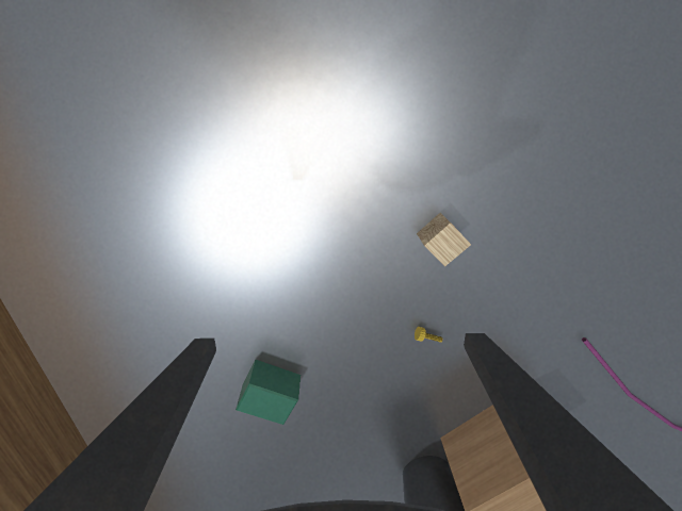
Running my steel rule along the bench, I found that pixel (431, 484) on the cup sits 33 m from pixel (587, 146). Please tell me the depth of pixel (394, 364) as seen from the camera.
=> 32.9 cm.
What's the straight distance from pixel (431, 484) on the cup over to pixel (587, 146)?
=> Roughly 33.1 cm. The 33 m figure must have the wrong number or unit.
